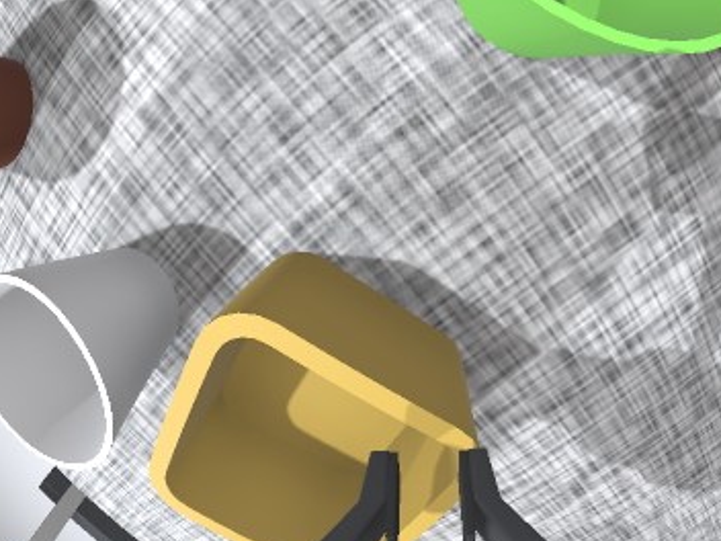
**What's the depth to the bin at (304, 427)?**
8.5 inches

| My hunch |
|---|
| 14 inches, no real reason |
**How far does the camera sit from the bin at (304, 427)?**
8.5 inches

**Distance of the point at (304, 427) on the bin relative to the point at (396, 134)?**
5.8 inches

